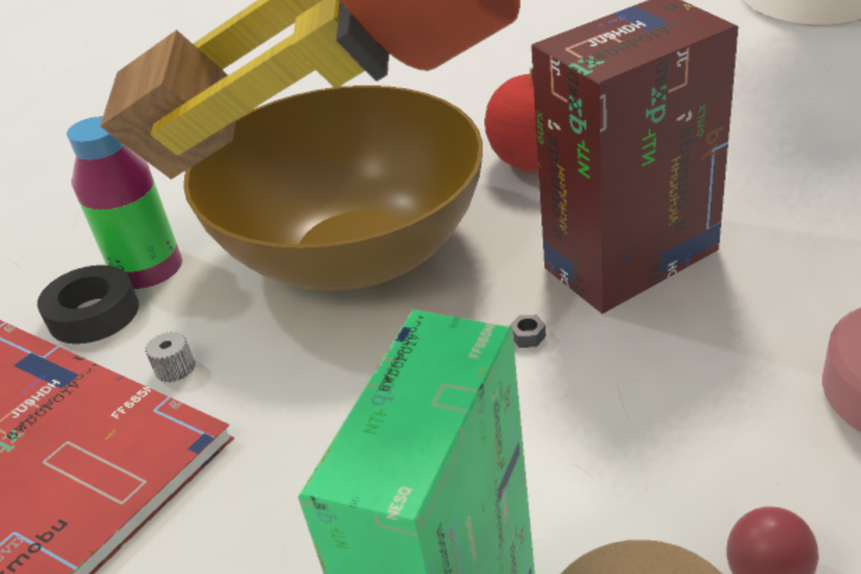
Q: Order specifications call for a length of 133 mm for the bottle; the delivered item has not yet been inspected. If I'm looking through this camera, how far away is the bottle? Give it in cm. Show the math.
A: Real size ≈ 11.5 cm
Edge pixels: (86, 119), (155, 284)
Size in pixels = √((155 - 86)² + (284 - 119)²) = 179 px
Focal length ≈ 990 px
Depth = focal length × real size / size in pixels = 990 × 11.5 / 179 = 63.6 cm
